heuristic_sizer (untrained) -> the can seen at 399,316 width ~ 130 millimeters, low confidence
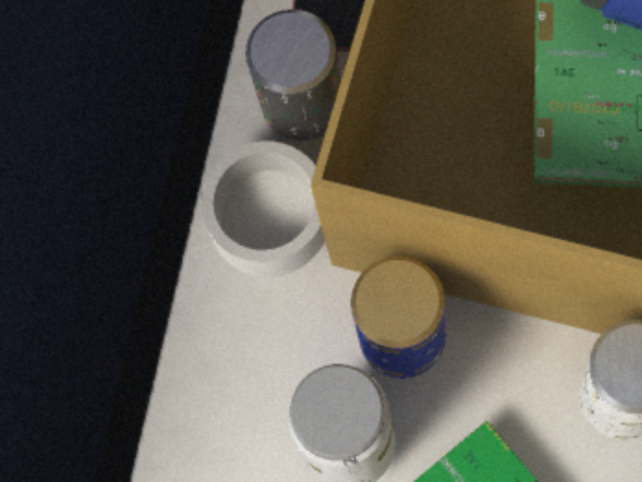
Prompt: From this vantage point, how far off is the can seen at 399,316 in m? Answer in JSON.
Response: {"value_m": 1.34}

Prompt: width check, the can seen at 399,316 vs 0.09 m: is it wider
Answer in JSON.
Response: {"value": false}

